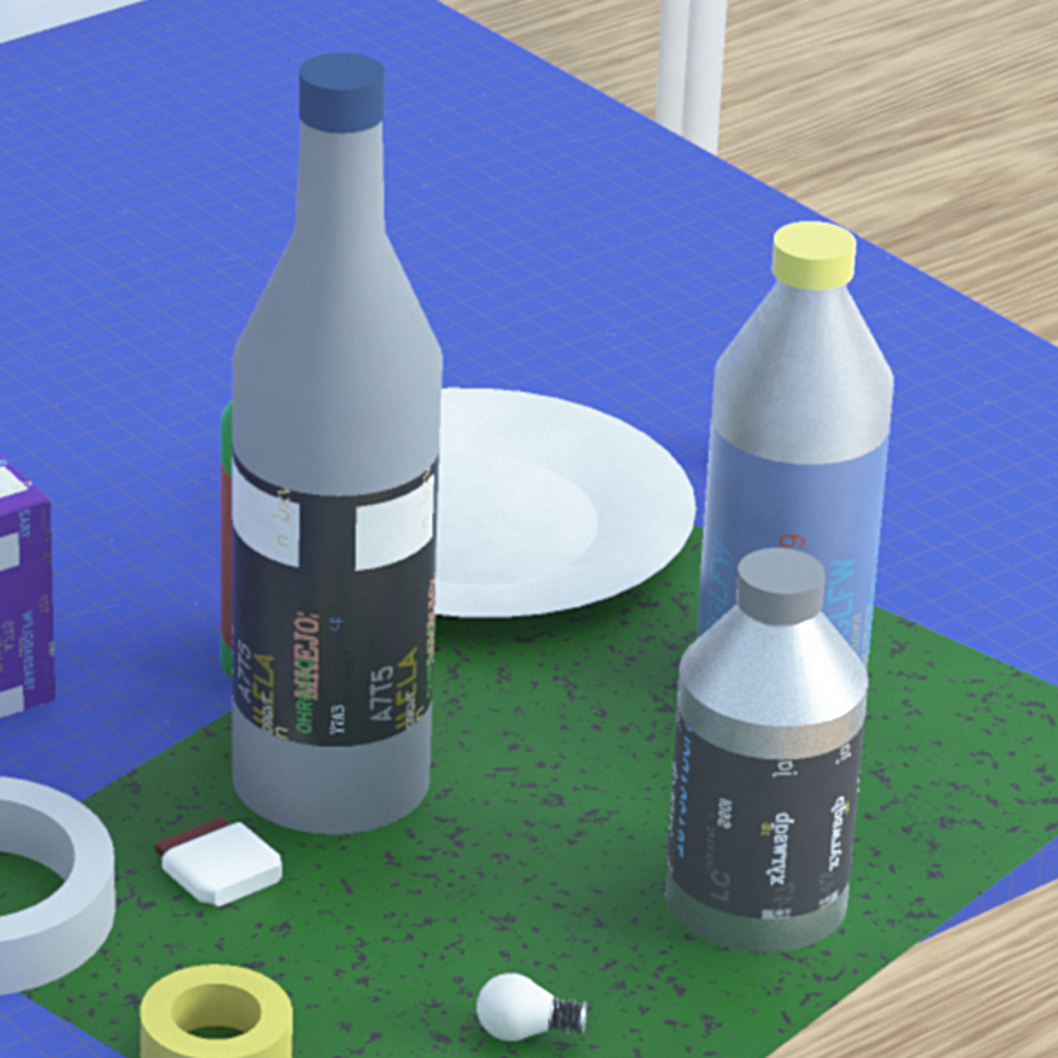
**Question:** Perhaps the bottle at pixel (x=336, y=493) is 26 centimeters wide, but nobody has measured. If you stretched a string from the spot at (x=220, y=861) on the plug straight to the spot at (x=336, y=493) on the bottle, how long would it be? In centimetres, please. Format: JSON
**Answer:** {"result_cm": 15}

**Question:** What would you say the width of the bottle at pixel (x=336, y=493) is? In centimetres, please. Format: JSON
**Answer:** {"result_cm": 7}

